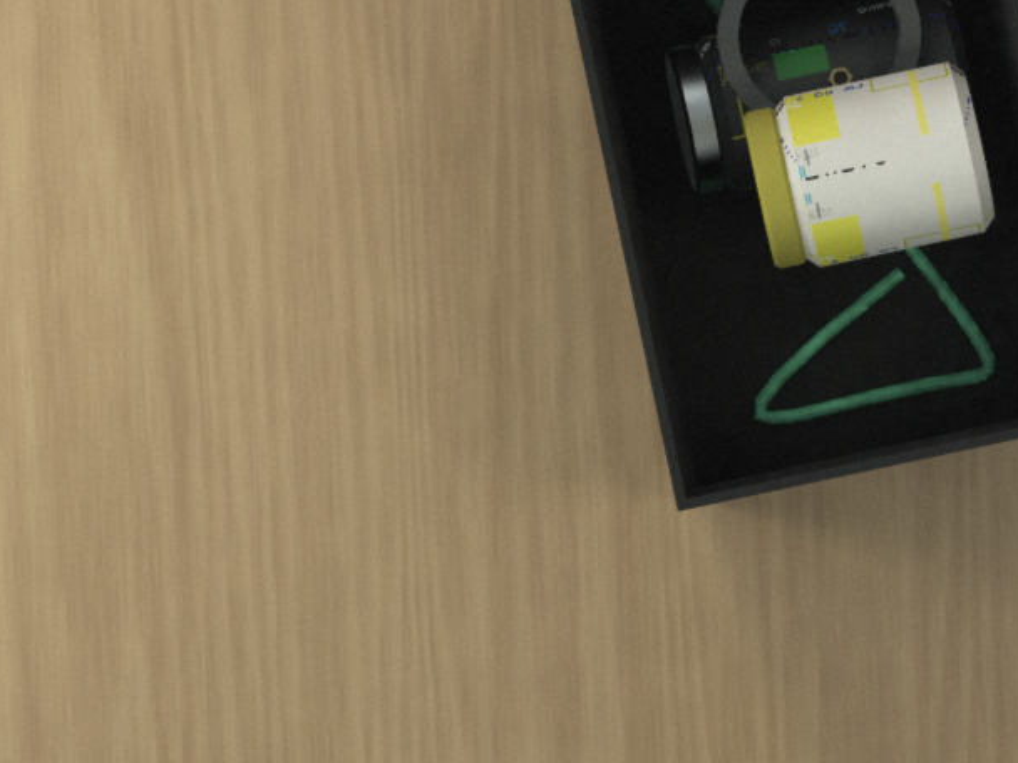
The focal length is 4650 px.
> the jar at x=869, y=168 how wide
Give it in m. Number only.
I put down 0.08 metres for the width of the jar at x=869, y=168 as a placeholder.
0.1
